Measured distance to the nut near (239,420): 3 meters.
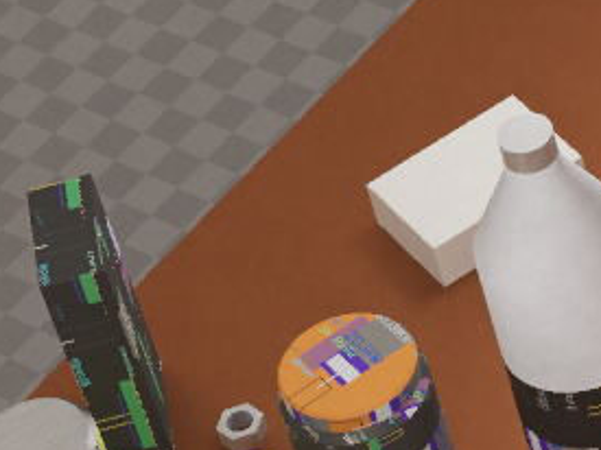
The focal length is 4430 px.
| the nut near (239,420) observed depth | 3 meters |
